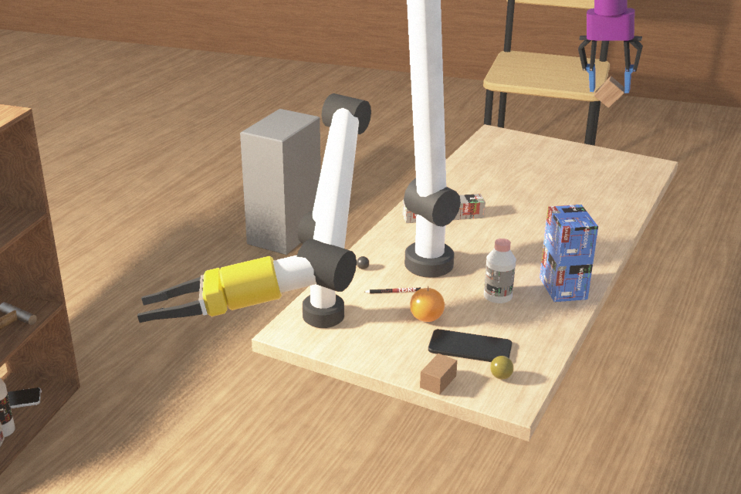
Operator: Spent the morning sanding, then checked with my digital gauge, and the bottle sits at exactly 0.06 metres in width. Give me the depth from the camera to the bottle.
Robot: 2 metres from the camera.
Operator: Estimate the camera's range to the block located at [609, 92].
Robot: The camera is 2.35 metres from the block located at [609, 92].
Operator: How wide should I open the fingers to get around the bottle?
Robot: 0.06 metres wide.
